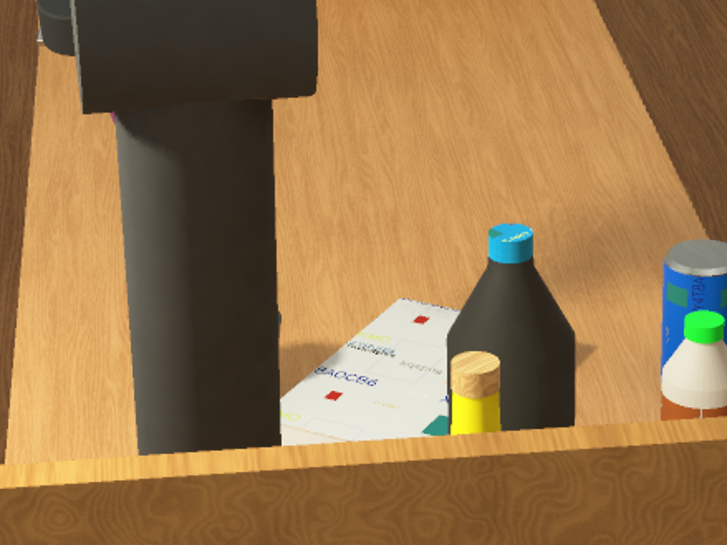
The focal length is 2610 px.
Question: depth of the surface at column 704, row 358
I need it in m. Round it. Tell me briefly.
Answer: Close to 2 m.

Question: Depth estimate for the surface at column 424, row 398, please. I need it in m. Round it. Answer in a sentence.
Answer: It's about 2.1 m away.

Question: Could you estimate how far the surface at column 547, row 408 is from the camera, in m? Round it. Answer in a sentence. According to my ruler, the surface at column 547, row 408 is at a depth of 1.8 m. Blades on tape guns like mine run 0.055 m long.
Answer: It's 1.8 m, as stated.

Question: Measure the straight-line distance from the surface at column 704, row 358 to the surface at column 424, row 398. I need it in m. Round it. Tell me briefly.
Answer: Straight line: 0.3 m.

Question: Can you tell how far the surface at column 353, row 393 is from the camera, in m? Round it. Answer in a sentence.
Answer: The depth is 2.2 m.

